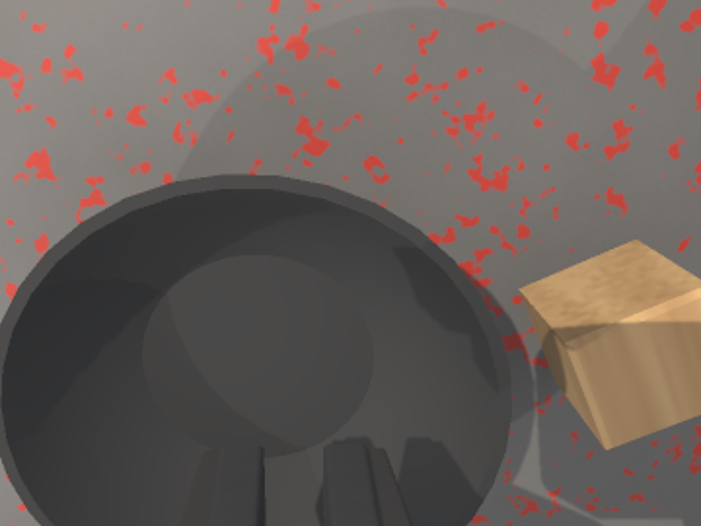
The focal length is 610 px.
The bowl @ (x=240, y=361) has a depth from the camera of 6.7 inches.
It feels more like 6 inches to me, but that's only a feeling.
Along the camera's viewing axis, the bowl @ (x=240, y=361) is 6.7 inches out.
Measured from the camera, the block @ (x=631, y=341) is 5.7 inches away.
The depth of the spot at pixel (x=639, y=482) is 8 inches.
